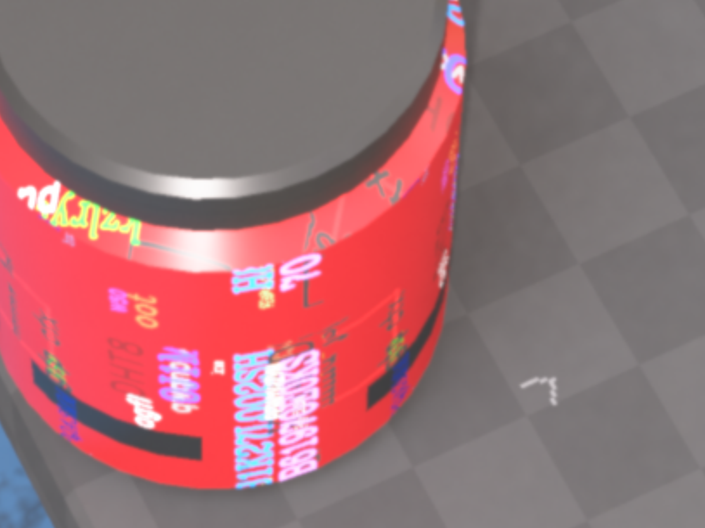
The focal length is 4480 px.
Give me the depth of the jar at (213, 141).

0.678 m

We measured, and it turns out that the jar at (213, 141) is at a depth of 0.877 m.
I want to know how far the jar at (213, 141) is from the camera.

0.877 m

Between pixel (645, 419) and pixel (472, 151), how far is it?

0.078 m

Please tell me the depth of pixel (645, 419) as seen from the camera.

1.003 m

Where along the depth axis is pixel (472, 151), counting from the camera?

1.034 m

